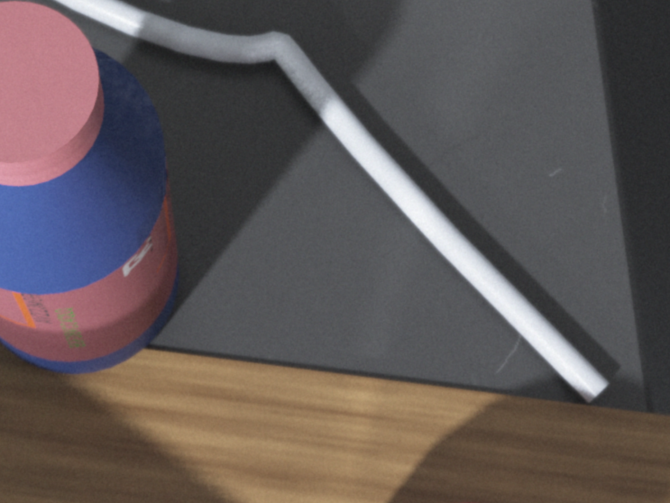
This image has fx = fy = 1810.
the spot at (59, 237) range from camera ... 0.337 m
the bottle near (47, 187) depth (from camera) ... 0.326 m
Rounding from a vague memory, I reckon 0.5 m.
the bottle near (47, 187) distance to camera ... 0.326 m
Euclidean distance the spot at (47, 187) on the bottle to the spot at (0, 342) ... 0.117 m
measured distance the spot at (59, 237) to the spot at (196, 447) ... 0.107 m
